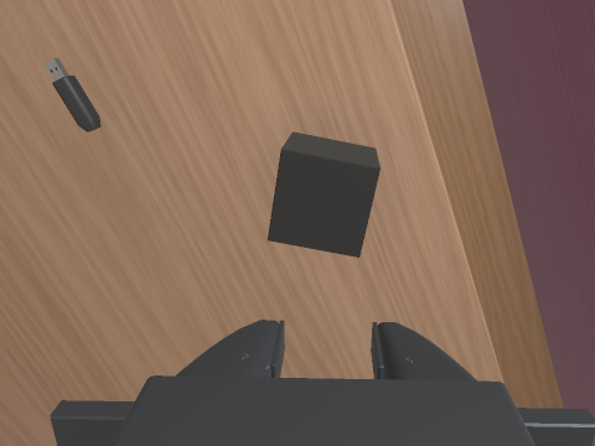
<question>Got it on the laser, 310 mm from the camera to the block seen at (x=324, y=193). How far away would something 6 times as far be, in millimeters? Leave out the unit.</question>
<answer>1860</answer>
